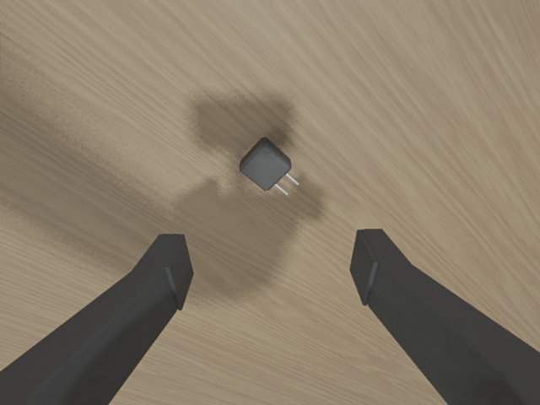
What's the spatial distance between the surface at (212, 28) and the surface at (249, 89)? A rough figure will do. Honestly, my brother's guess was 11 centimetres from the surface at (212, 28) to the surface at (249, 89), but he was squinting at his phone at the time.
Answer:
4 centimetres.
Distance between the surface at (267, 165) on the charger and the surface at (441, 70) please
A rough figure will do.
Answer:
14 centimetres.
